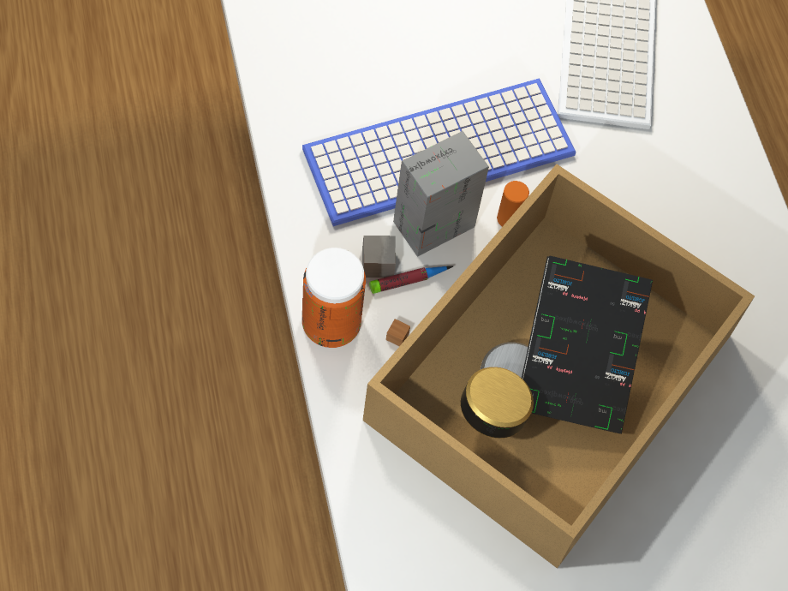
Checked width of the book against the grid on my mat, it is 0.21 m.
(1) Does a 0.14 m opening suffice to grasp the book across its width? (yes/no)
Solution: no
